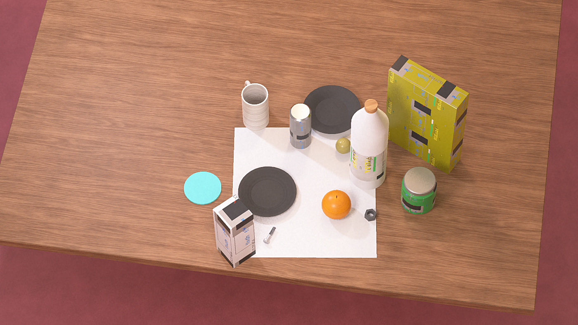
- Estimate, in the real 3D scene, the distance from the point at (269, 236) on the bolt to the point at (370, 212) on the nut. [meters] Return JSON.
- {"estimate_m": 0.25}
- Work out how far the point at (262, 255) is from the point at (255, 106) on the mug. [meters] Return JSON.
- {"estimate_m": 0.37}
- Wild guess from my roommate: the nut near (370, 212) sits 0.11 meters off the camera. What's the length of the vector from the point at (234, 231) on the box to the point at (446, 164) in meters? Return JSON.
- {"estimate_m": 0.58}
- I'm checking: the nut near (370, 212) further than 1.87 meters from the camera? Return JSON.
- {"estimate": true}
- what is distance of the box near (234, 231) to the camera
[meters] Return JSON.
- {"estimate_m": 3.86}
